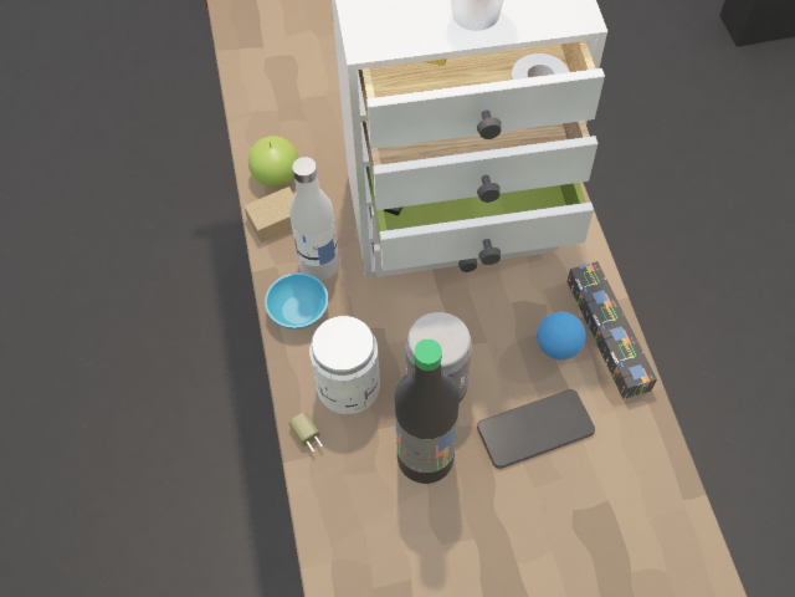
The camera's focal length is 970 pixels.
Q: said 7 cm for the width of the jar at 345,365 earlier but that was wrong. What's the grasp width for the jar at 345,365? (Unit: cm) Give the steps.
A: Depth ≈ 123.5 cm
Edge pixels: (313, 368), (378, 361)
Span in pixels = √((378 - 313)² + (368 - 361)²) = 65 px
Real span = depth × span in pixels / focal length = 123.5 × 65 / 970 = 8.3 cm
